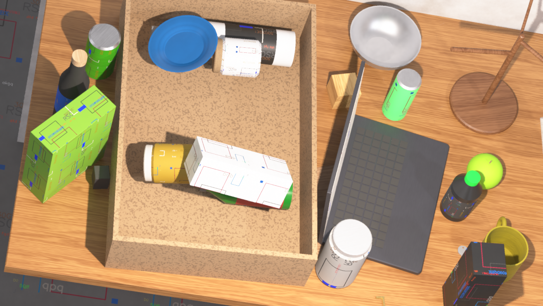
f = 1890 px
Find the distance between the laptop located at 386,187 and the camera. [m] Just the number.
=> 3.9
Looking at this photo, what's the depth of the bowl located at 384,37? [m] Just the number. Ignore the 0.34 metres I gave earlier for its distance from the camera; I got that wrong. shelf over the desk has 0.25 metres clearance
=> 4.1
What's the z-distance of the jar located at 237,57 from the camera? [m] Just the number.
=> 3.86
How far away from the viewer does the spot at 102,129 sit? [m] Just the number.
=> 3.69
